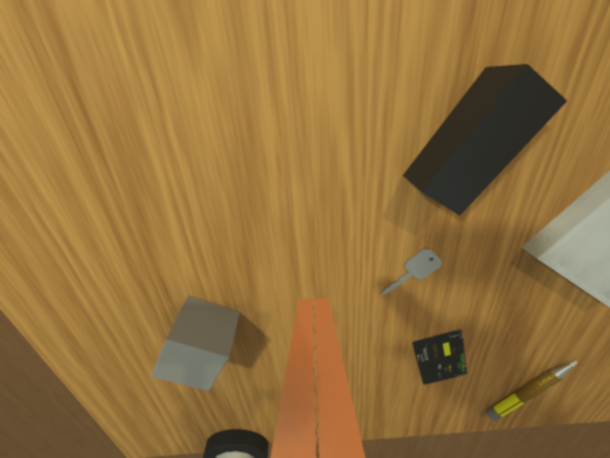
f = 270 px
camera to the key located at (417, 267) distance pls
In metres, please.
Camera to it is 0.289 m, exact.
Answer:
0.289 m.
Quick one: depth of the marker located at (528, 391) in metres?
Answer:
0.396 m.
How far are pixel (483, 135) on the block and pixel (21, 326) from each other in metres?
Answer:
0.507 m.
